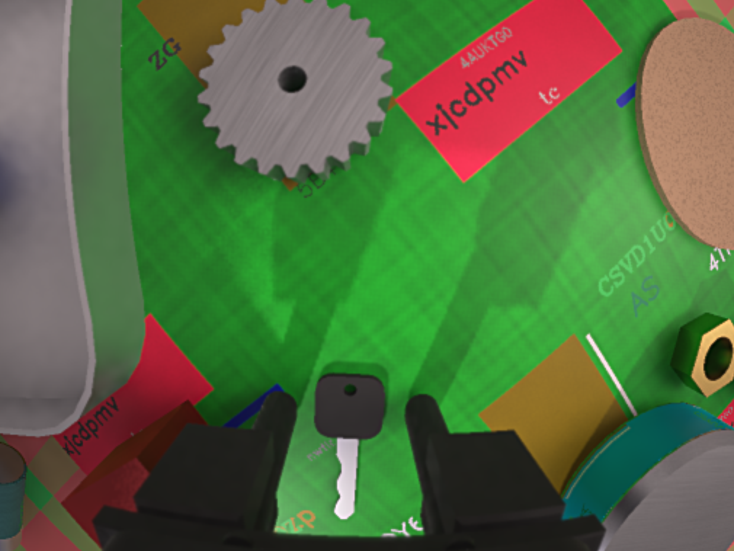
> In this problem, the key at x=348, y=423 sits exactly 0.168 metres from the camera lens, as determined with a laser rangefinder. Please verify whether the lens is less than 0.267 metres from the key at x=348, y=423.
yes
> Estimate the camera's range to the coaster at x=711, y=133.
The depth is 0.154 metres.
